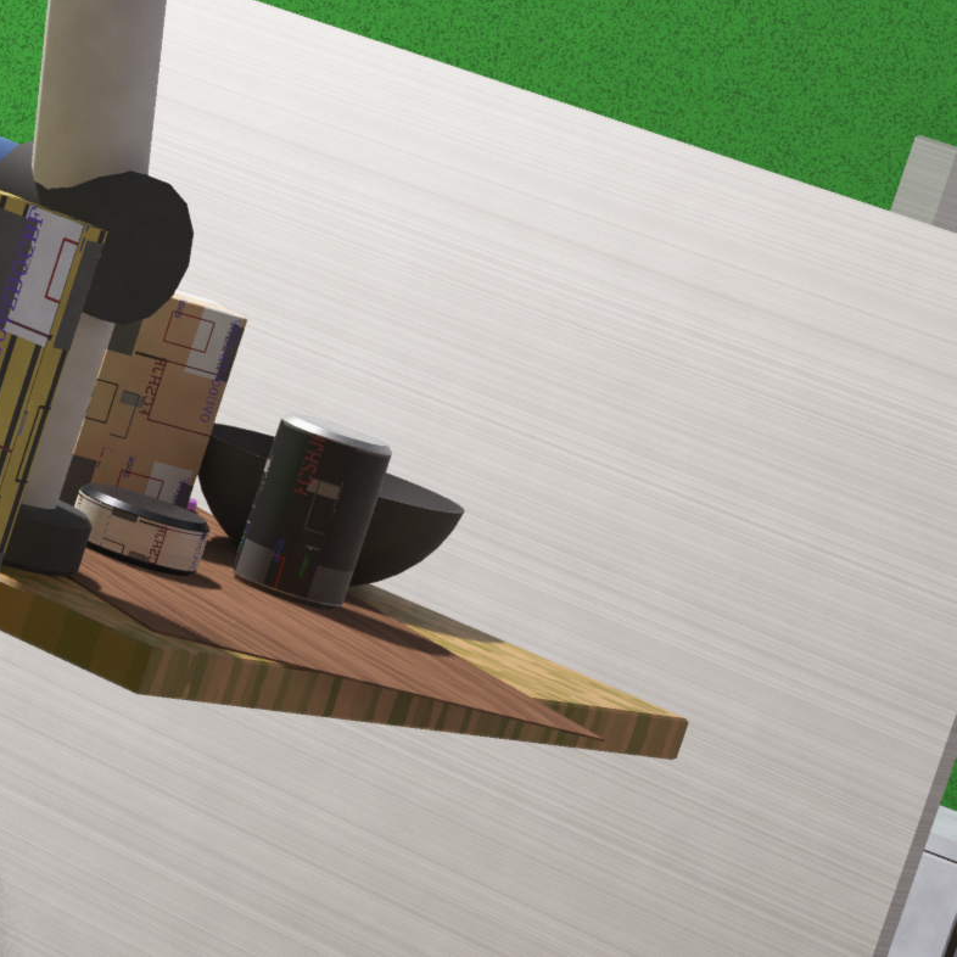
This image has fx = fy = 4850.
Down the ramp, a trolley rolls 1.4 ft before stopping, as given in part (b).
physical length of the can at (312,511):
0.4 ft
